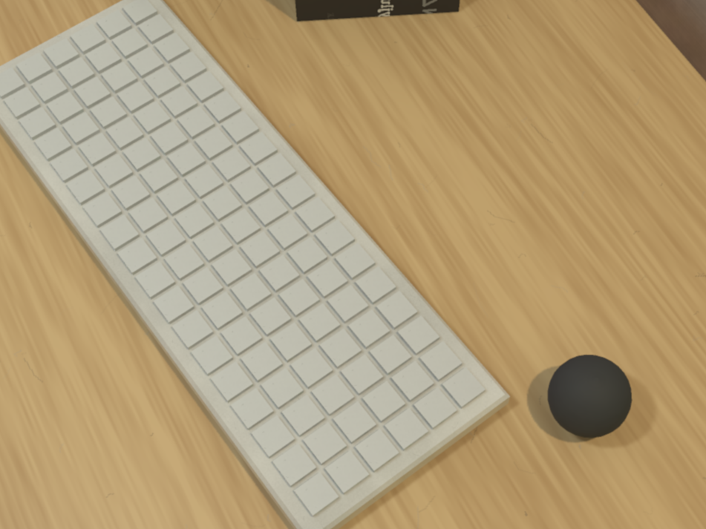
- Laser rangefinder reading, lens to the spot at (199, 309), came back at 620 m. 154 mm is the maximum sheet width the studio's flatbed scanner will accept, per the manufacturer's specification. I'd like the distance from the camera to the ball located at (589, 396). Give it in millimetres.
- The ball located at (589, 396) sits about 562 mm away.
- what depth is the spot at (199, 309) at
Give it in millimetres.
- 620 m can't be right. It looks like about 619 mm.
